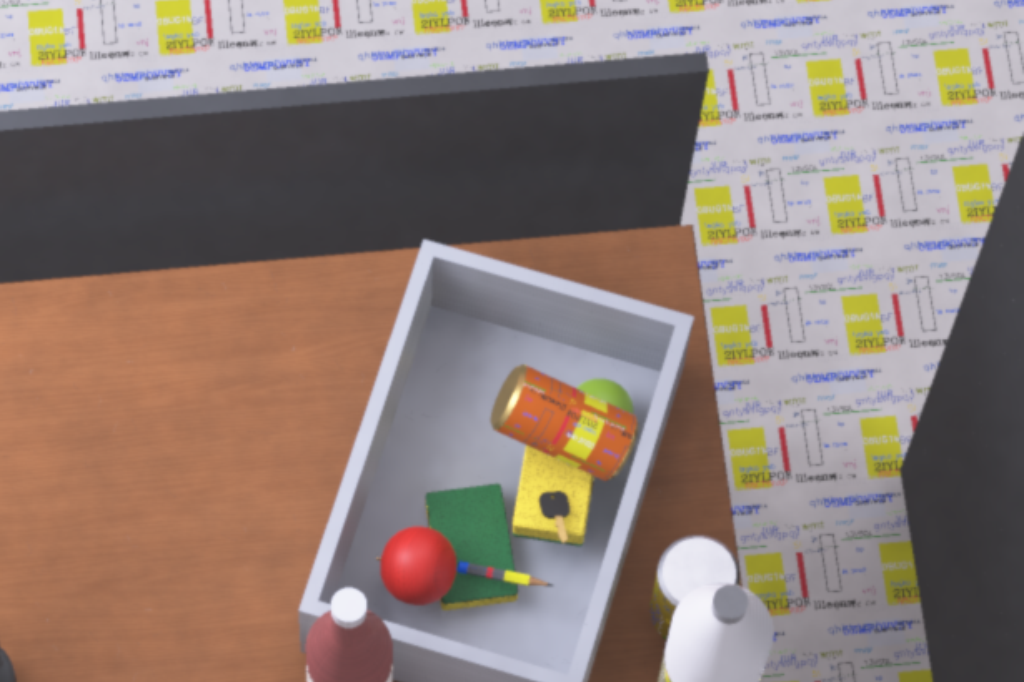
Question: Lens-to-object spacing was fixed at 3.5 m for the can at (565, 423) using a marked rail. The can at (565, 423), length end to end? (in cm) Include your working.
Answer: Distance ≈ 350.0 cm (as stated)
Edges: (498, 392), (630, 452)
Span in pixels = √((630 - 498)² + (452 - 392)²) = 145 px
Focal length ≈ 3860 px
Physical span = distance × span in pixels / focal length = 350.0 × 145 / 3860 = 13.1 cm
